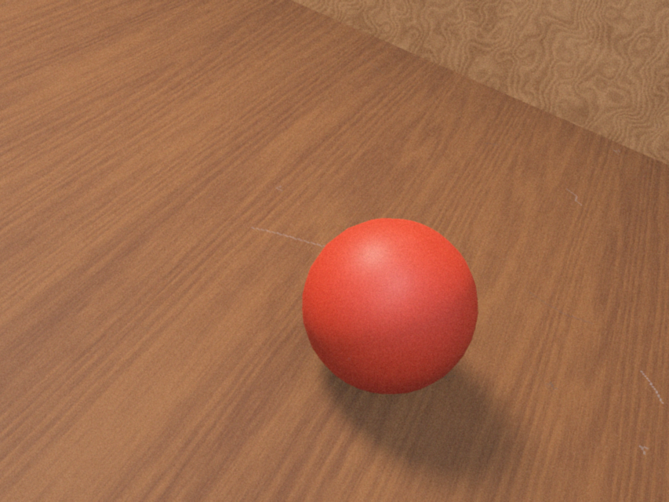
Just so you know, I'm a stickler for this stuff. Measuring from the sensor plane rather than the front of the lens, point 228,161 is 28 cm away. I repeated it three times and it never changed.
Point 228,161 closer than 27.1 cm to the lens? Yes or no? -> no
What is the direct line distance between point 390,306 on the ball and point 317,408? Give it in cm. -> 3.7
